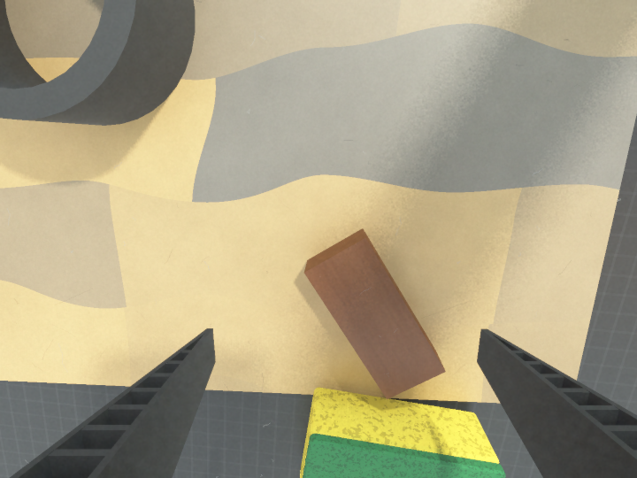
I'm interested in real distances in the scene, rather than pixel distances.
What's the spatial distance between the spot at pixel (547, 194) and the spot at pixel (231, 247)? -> About 0.16 metres.
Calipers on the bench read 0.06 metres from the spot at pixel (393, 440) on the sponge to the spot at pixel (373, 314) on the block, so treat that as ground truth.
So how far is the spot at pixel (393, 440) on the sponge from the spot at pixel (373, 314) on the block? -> 0.06 metres.
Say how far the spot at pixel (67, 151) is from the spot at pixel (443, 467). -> About 0.23 metres.
